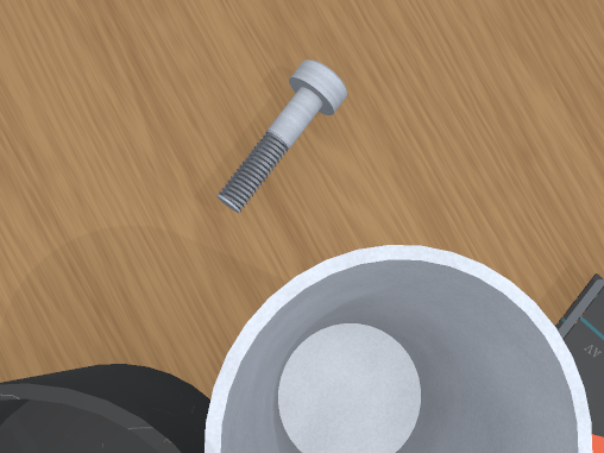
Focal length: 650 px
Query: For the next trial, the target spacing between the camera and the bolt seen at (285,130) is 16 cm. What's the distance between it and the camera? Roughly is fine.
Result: 22 cm.
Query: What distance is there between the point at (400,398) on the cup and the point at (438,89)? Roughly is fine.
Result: 11 cm.
